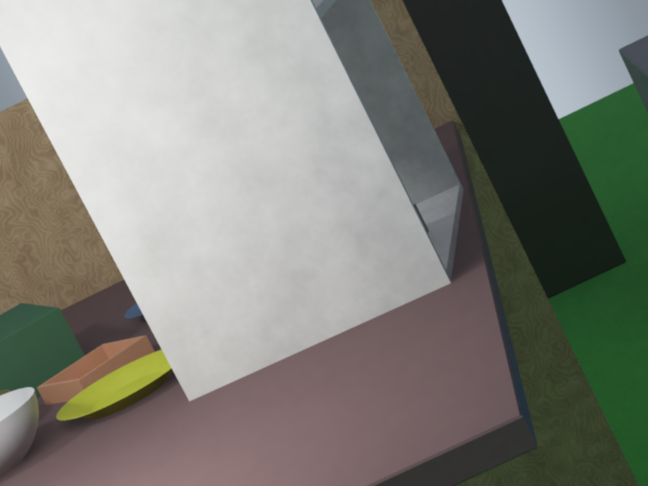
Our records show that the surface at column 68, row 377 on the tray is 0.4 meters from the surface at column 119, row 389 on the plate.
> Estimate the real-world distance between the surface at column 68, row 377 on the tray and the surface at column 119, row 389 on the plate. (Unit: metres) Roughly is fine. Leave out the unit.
0.4
